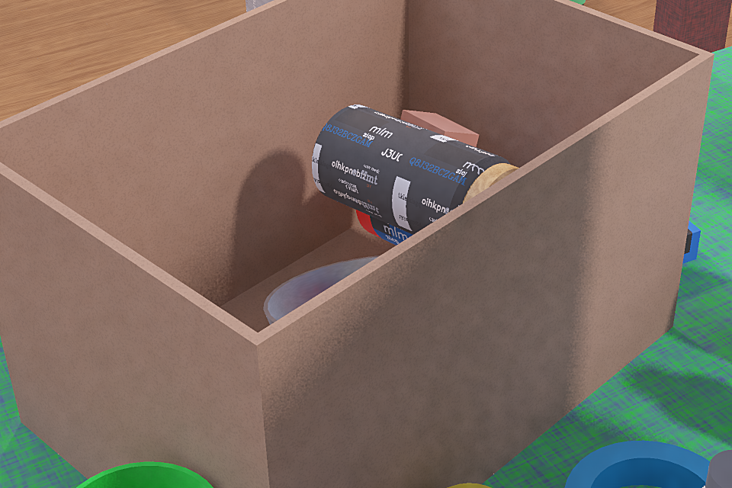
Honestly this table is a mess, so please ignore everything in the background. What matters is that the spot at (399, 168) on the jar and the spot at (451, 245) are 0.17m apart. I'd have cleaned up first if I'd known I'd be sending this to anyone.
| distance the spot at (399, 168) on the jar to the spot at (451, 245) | 0.17m. |
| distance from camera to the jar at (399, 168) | 0.96m. |
